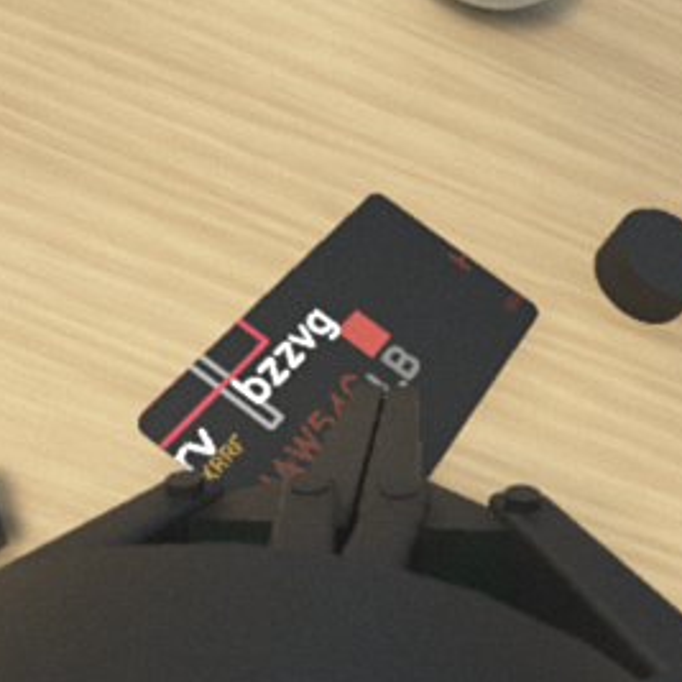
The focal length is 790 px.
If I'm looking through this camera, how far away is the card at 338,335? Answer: 18.2 cm
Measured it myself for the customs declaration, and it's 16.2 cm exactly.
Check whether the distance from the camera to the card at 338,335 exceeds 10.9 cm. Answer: yes
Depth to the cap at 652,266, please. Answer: 17.4 cm
